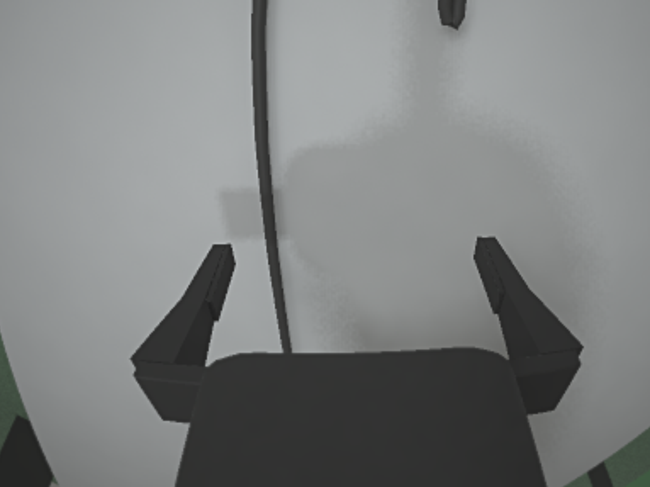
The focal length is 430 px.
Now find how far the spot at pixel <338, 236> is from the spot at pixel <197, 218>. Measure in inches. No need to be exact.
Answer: 3 inches
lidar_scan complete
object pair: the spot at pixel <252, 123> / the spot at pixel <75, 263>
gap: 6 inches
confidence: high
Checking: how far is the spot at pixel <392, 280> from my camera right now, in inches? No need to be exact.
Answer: 9 inches
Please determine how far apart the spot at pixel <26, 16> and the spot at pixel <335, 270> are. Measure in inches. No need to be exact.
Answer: 8 inches
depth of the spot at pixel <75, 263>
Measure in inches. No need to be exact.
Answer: 9 inches
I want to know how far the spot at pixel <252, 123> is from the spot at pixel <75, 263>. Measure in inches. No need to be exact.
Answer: 6 inches
